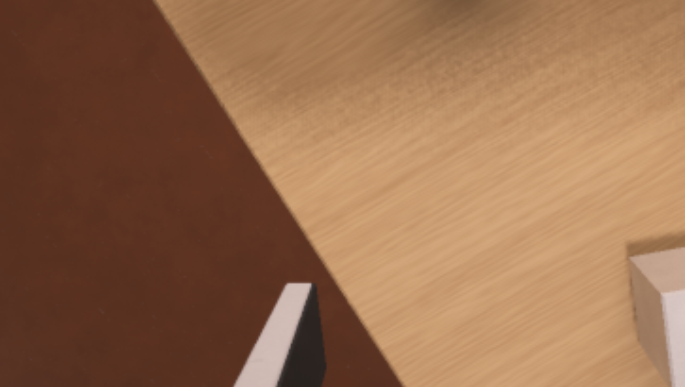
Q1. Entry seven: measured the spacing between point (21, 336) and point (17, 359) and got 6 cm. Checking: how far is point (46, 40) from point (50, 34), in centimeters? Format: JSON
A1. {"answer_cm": 1.6}

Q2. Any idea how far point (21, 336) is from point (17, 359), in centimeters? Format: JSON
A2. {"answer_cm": 6}

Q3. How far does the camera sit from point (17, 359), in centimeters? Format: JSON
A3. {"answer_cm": 184.8}

